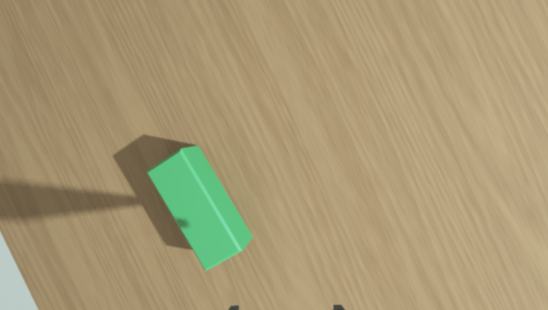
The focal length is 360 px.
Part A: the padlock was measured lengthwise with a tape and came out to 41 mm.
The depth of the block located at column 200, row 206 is 227 mm.
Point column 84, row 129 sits 272 mm from the camera.
